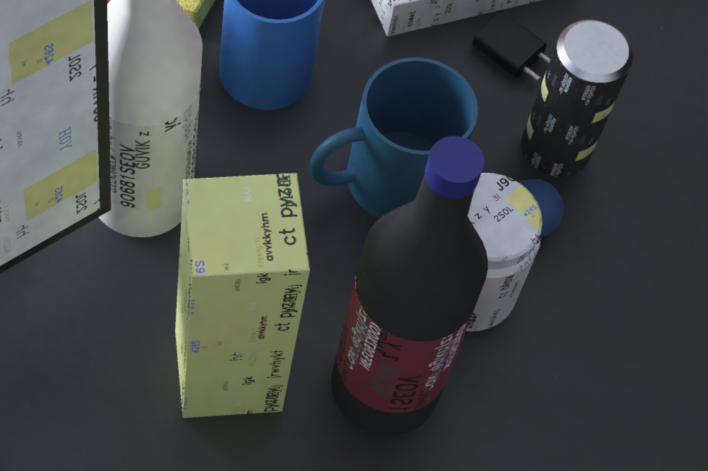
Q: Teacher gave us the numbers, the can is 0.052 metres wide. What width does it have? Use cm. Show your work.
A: Real size = 5.2 cm (your figure)
There's nothing to calculate: the width is 5.2 cm.
